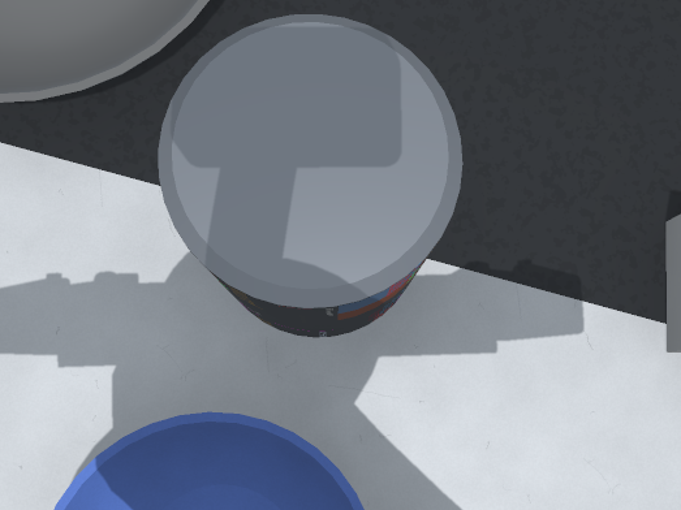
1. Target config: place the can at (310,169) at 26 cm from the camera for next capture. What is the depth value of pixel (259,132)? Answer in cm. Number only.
20.1
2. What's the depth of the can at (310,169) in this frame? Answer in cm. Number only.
20
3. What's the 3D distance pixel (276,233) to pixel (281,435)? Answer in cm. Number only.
9.3
